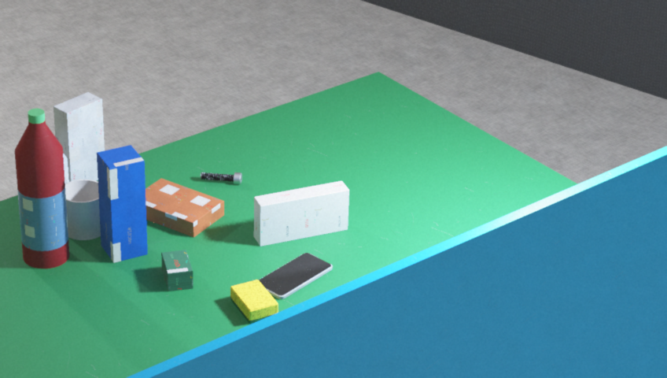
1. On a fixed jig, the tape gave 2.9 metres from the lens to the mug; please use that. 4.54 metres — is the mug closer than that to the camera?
yes
